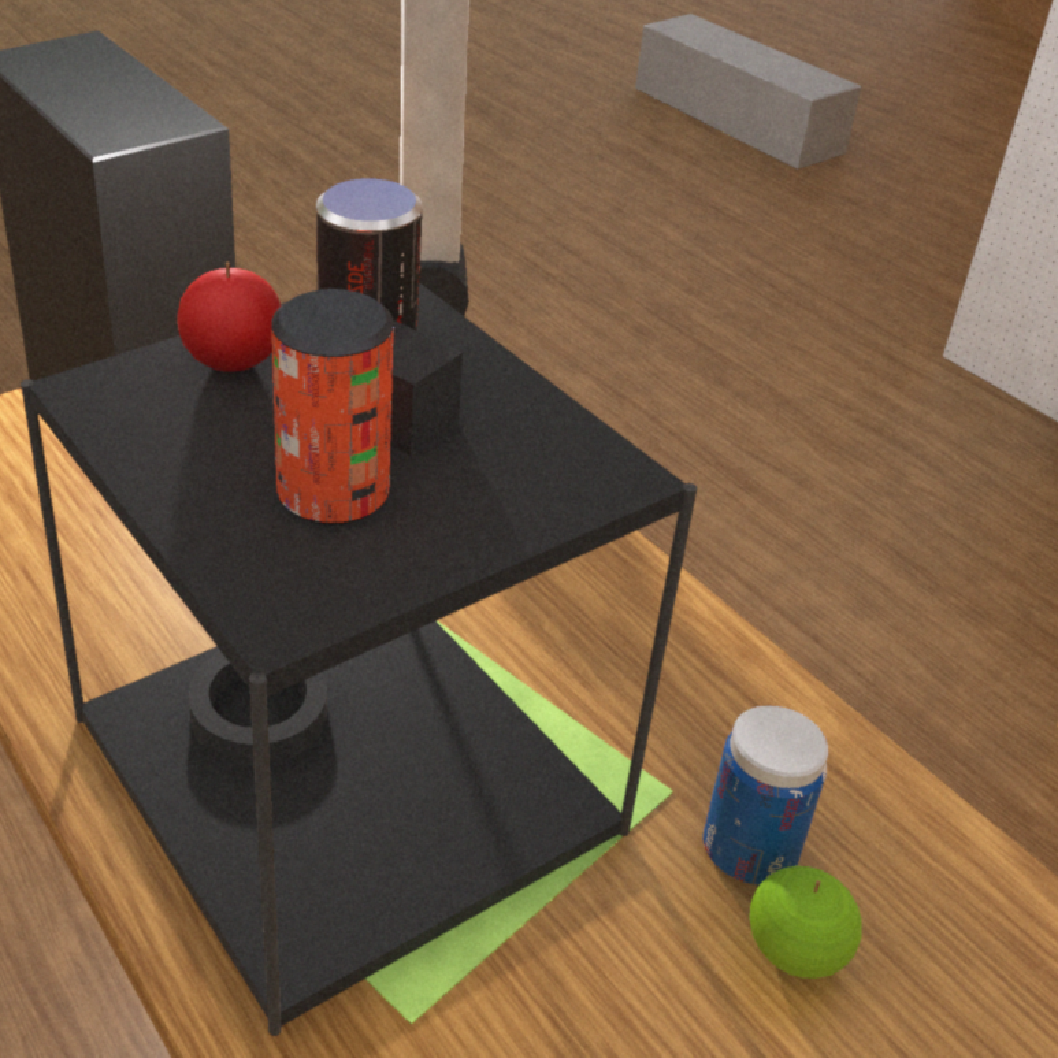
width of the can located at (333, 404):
0.06 m
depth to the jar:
0.92 m
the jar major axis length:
0.13 m
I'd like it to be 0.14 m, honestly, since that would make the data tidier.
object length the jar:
0.13 m
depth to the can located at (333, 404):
0.74 m
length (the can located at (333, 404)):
0.13 m
